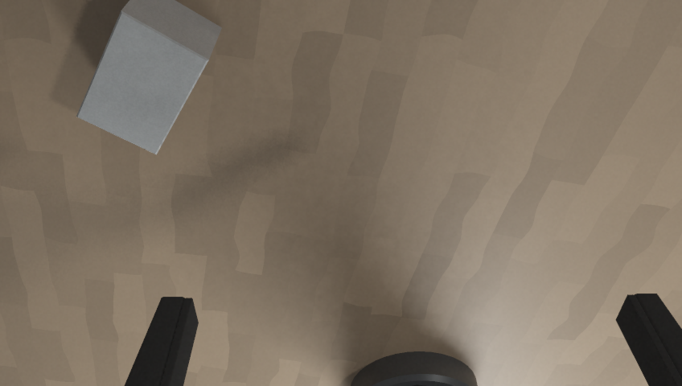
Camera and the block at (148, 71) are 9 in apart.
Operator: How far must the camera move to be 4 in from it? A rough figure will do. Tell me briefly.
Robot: That would be 5 in.
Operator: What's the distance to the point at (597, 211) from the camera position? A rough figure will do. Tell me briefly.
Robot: 13 in.
